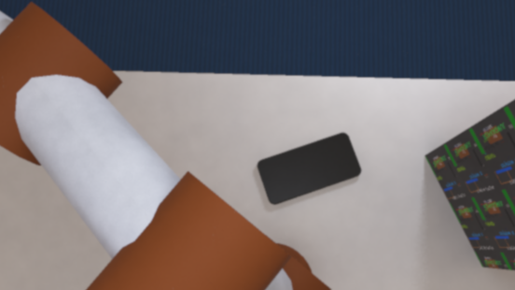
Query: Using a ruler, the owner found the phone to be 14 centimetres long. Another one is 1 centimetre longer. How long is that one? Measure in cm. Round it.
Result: 15
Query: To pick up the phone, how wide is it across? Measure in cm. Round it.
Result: 7
